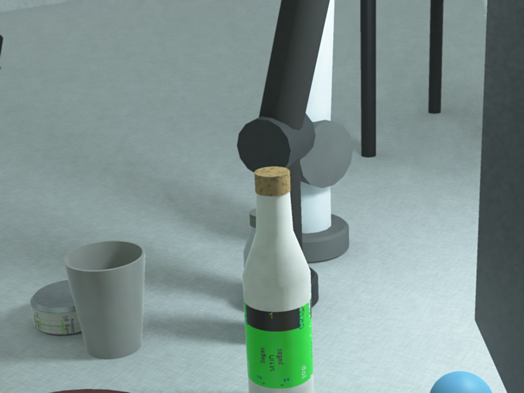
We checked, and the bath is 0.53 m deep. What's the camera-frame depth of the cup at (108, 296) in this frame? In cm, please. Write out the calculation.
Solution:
Actual span ≈ 7.2 cm
Opposite edges: (73, 299), (143, 299)
Span in pixels = 143 − 73 = 70 px
Focal length ≈ 840 px
Distance from the camera = focal length × actual span ÷ span in pixels = 840 × 7.2 ÷ 70 = 86.4 cm
